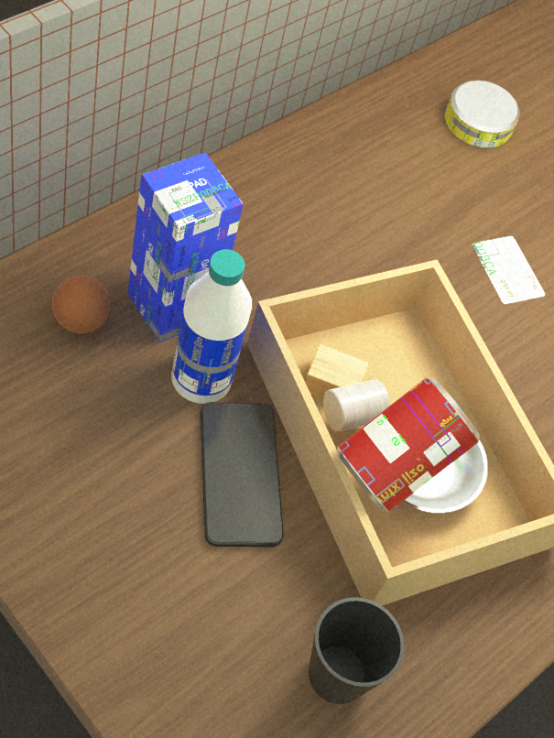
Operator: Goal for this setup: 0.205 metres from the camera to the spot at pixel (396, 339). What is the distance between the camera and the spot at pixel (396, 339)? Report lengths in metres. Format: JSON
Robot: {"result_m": 1.241}
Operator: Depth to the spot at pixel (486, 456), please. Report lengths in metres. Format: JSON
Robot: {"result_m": 1.182}
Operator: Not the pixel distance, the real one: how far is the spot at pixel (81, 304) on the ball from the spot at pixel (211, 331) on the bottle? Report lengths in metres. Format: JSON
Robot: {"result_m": 0.156}
